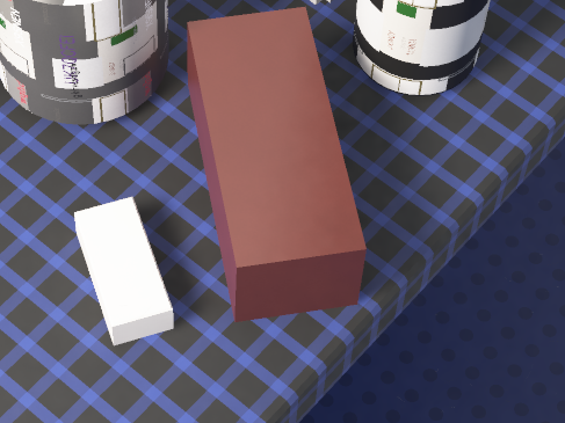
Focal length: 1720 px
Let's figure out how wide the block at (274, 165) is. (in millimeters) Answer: 55
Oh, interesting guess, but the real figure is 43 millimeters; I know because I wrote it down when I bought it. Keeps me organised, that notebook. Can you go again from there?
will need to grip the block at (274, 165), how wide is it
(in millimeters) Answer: 43
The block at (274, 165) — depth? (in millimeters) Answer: 509
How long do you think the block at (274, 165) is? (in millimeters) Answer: 95
